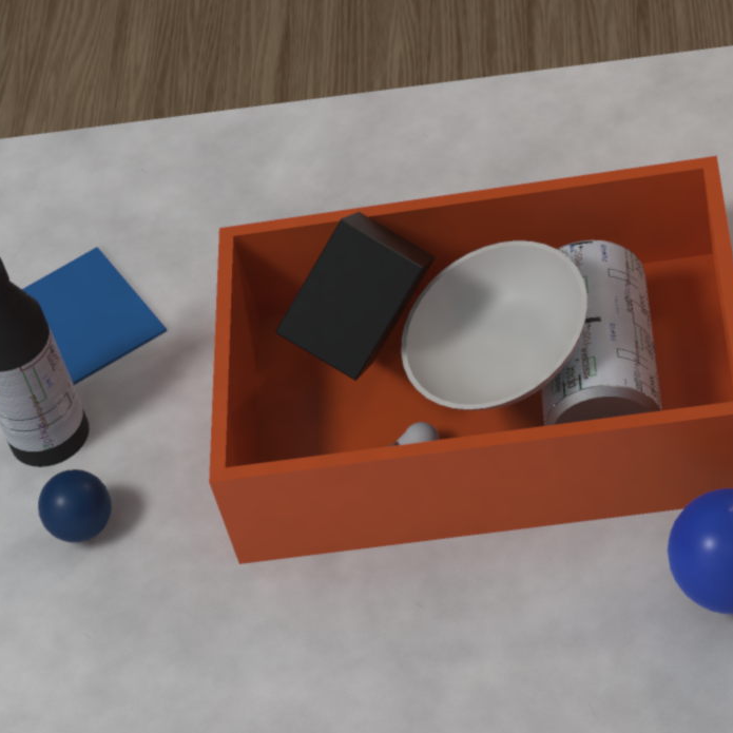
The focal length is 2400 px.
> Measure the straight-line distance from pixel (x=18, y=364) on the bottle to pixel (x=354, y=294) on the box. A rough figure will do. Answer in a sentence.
Going straight from pixel (x=18, y=364) on the bottle to pixel (x=354, y=294) on the box covers 0.2 metres.
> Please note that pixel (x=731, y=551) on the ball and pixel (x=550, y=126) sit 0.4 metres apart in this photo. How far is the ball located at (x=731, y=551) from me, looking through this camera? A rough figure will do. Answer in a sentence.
The ball located at (x=731, y=551) is at a depth of 1.2 metres.
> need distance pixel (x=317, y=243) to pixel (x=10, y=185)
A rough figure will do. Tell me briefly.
The 3D distance between pixel (x=317, y=243) and pixel (x=10, y=185) comes to 0.3 metres.
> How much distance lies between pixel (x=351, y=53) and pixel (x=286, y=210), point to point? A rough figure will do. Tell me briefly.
The straight-line distance between pixel (x=351, y=53) and pixel (x=286, y=210) is 1.4 metres.
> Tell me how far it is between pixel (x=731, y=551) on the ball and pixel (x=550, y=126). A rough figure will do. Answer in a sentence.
The straight-line distance between pixel (x=731, y=551) on the ball and pixel (x=550, y=126) is 0.4 metres.
